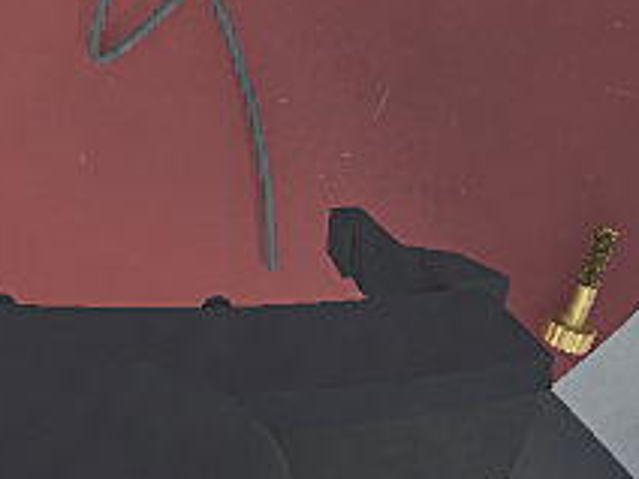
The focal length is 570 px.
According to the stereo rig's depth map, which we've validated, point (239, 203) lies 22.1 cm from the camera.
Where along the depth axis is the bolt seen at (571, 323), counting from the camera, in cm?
The bolt seen at (571, 323) sits 27.3 cm from the camera.
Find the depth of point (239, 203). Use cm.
Relative to the camera, point (239, 203) sits at a depth of 22.1 cm.
